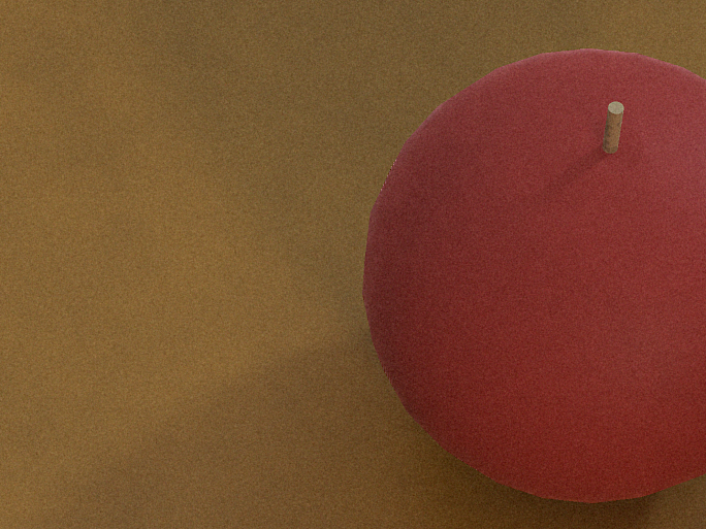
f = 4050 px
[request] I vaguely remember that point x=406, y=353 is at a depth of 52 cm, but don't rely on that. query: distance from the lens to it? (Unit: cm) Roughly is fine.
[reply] about 66 cm
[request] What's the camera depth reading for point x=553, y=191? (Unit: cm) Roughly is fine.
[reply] about 64 cm
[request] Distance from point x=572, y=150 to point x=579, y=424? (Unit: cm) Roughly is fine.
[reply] about 4 cm
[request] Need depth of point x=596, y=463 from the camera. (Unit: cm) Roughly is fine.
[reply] about 65 cm
